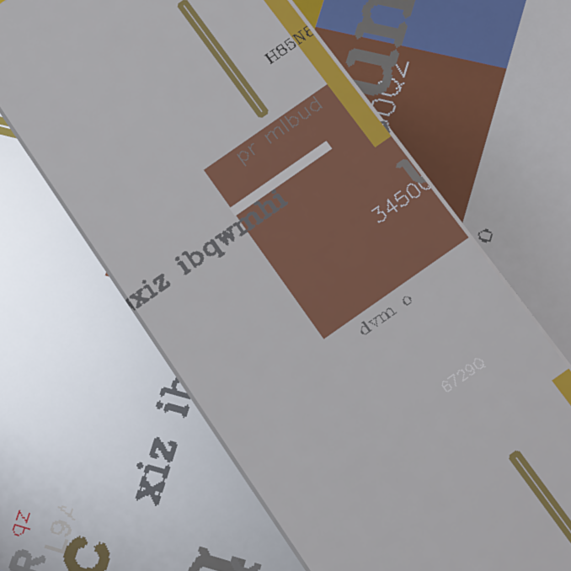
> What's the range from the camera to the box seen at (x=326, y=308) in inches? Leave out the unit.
11.7
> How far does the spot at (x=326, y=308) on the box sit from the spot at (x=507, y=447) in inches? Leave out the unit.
1.7
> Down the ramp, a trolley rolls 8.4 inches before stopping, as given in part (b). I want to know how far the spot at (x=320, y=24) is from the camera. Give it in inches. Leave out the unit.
16.8
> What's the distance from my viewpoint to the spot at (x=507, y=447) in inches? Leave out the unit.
11.2
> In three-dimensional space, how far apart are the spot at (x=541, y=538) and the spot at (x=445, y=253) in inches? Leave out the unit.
2.2
